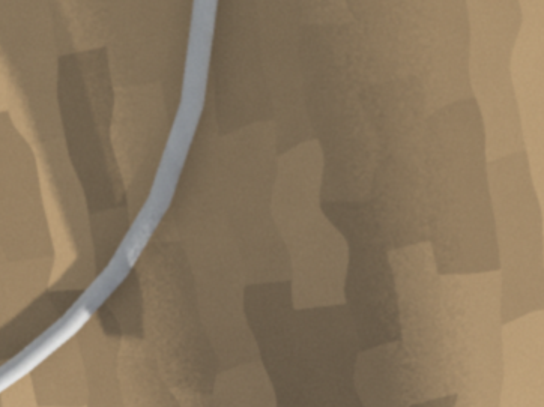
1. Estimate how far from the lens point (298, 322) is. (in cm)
Roughly 15.1 cm.
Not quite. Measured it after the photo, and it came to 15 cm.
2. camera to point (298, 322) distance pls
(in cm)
The camera is 15 cm from point (298, 322).
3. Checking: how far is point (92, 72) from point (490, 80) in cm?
8.7 cm
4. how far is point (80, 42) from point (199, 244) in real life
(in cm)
I get 5.3 cm.
